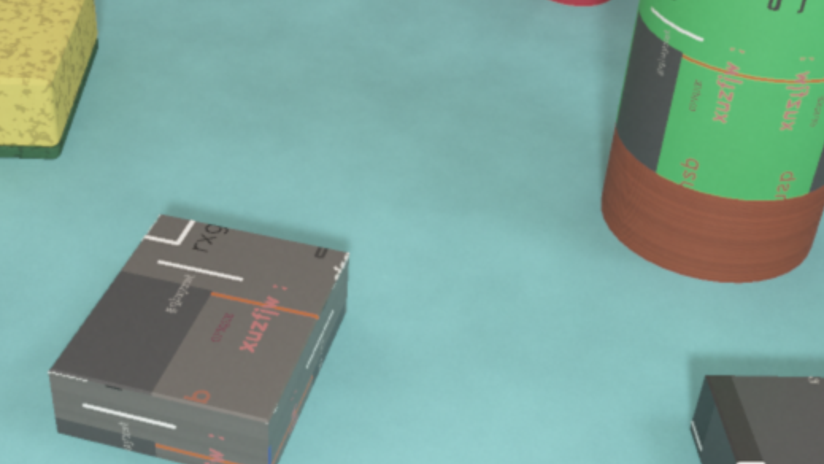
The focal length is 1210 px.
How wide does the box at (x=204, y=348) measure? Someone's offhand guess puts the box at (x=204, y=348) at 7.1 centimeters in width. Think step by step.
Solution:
Distance from the camera ~ 40.6 cm
Edges: (88, 314), (318, 371)
Size in the image = sqrt((318 - 88)**2 + (371 - 314)**2) = 237 px
Actual size = distance from the camera * size in the image / focal length = 40.6 * 237 / 1210 = 8.0 cm
